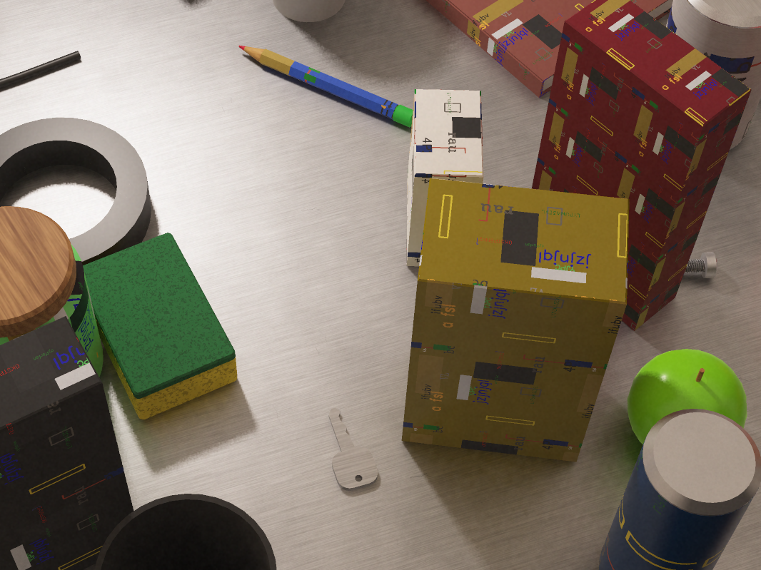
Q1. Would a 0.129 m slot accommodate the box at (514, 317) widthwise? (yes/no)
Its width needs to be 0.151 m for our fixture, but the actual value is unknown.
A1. yes

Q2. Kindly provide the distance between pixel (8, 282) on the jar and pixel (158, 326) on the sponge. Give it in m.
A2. 0.104 m

